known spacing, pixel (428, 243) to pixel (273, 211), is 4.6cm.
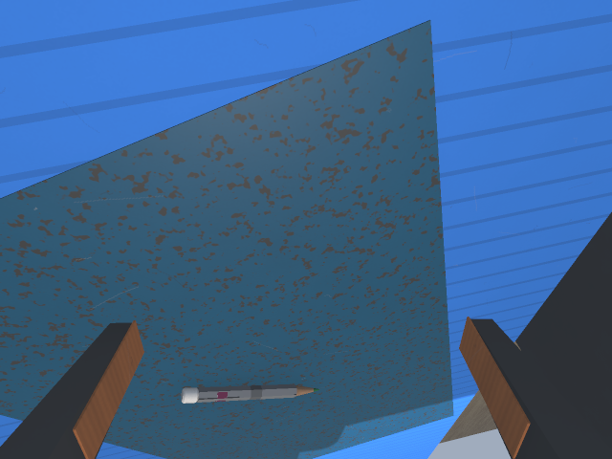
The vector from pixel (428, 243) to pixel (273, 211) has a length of 4.6cm.
